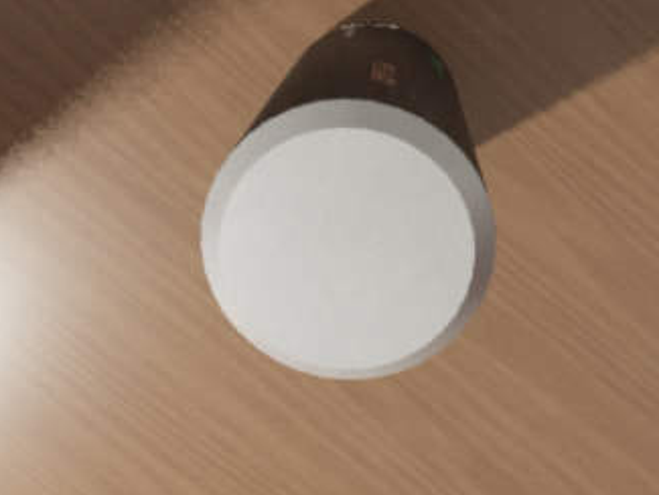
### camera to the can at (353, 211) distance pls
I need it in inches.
Around 6.7 inches

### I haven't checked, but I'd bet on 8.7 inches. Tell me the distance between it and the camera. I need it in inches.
Around 6.7 inches

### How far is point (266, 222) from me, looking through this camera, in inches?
Around 6.8 inches

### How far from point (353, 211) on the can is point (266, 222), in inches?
Around 0.6 inches

